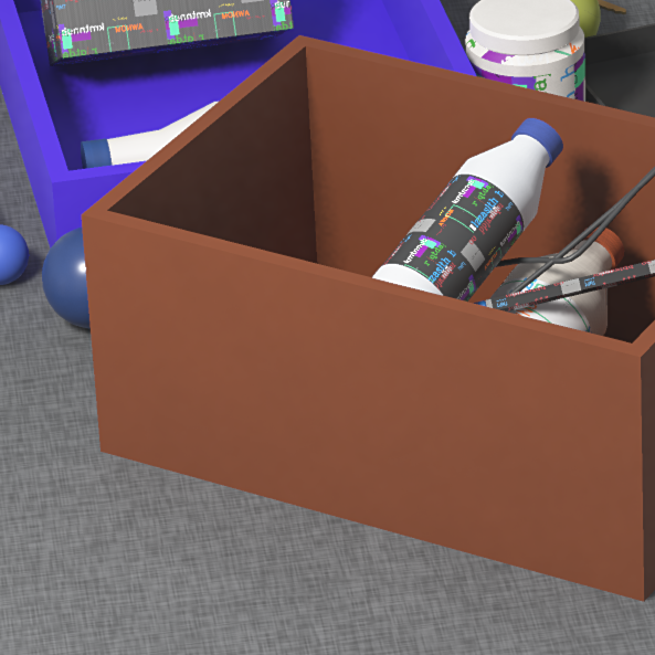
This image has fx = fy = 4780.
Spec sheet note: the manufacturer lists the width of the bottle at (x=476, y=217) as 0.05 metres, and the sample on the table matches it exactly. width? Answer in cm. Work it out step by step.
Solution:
Actual size = 5.0 cm, as given
There's nothing to calculate: the width is 5.0 cm.
